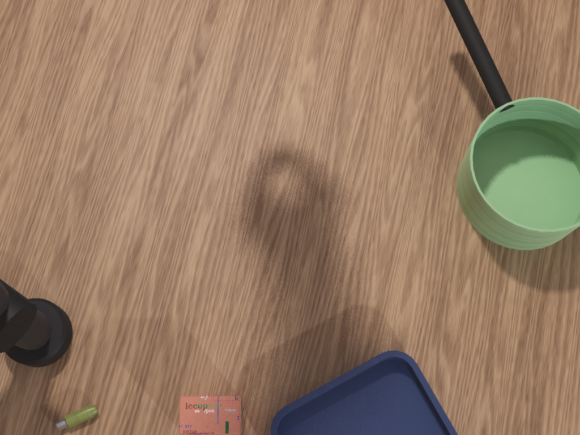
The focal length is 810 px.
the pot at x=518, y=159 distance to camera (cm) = 105.7
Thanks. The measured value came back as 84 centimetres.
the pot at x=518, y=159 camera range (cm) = 84
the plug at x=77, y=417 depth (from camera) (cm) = 75.9
